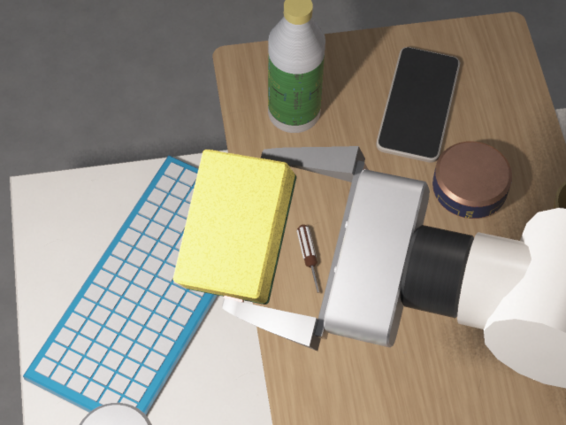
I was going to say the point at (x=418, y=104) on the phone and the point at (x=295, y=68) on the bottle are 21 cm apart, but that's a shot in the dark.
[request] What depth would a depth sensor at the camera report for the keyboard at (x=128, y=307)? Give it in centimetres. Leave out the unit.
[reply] 130.8
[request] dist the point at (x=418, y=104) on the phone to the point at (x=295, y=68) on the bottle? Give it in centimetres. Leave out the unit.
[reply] 18.9
